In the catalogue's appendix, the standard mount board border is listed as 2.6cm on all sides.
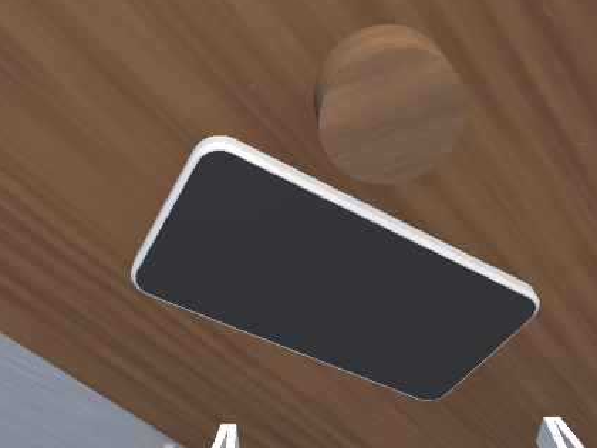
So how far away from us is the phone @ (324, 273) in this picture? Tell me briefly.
Close to 22cm.
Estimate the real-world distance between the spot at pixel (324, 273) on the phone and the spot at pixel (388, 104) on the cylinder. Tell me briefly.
Roughly 7.3cm.
